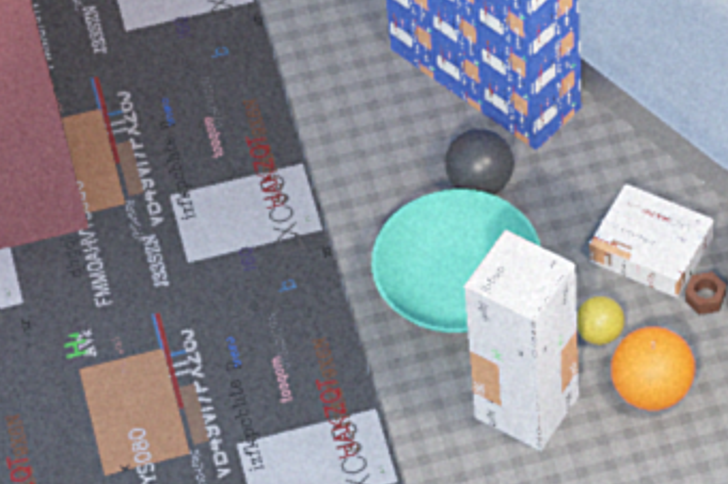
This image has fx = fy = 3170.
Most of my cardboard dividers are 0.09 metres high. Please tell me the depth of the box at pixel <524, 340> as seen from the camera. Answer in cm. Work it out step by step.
Actual size ~ 8.9 cm
Edge pixels: (471, 342), (576, 339)
Apparent size = sqrt((576 - 471)**2 + (342 - 339)**2) = 105 px
Distance from the camera = focal length * actual size / apparent size = 3170 * 8.9 / 105 = 268.7 cm
